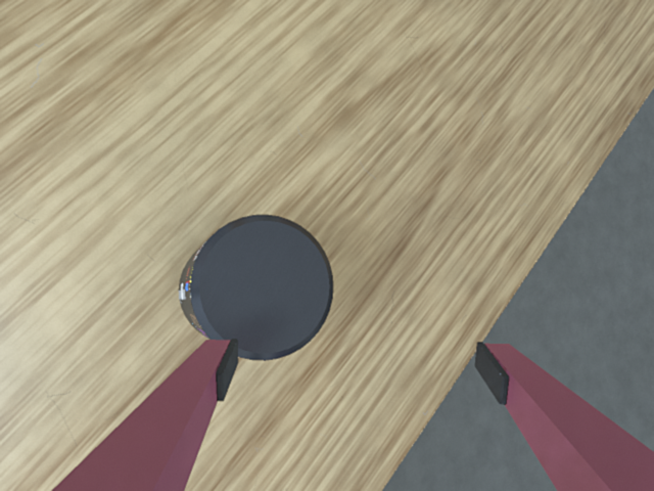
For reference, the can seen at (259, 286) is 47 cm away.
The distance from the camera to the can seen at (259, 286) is 47 cm.
